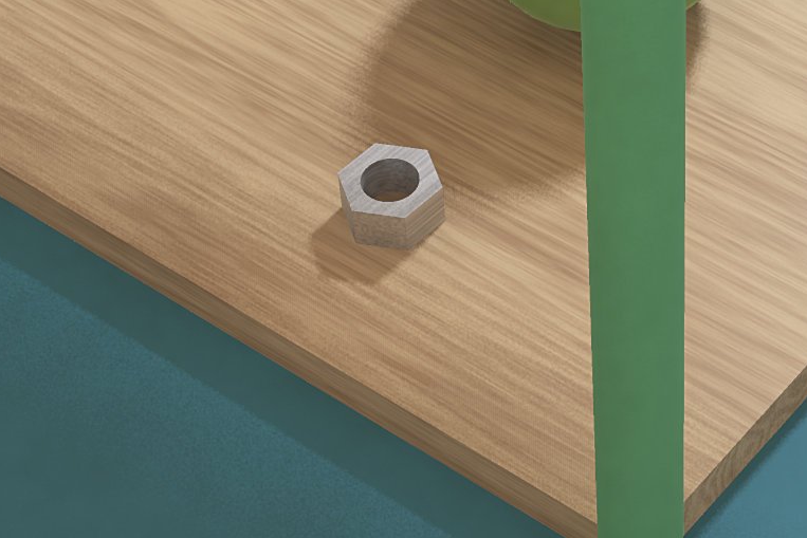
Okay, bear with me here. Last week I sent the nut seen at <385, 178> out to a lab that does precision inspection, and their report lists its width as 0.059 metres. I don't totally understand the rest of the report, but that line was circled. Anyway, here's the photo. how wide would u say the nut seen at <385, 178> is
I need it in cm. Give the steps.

Physical size = 5.9 cm (from the question)
So the width is 5.9 cm.
